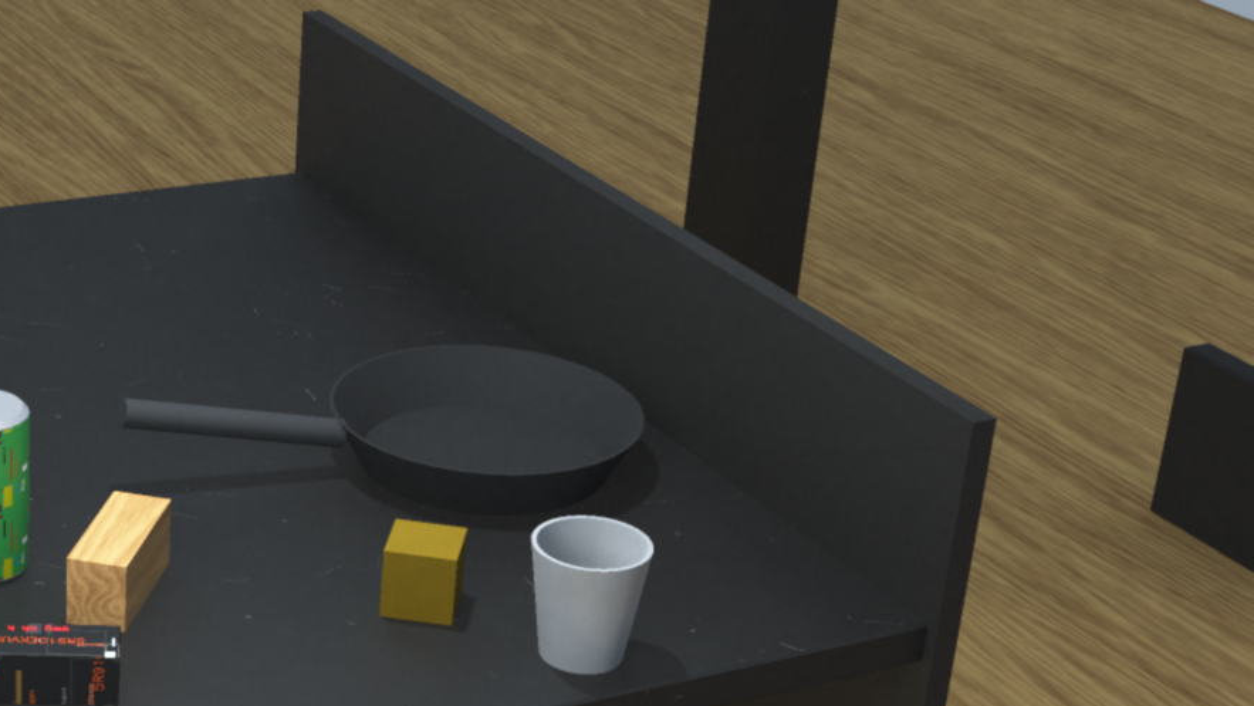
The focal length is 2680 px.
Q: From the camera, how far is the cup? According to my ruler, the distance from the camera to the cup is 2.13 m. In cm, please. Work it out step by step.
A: Depth = 213.0 cm (your figure)
There's nothing to calculate: the depth is 213.0 cm.
